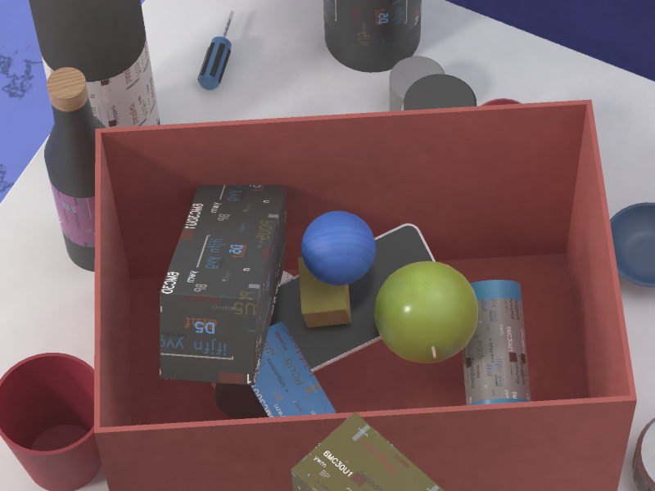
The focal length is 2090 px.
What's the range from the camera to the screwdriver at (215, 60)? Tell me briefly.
Roughly 1.88 m from the viewpoint.
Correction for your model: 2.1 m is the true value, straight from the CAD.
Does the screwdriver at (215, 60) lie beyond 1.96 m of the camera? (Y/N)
Y
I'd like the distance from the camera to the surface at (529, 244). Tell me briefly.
1.98 m from the camera.
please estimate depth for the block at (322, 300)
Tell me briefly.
That's 1.8 m.
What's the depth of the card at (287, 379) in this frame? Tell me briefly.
The depth is 1.82 m.
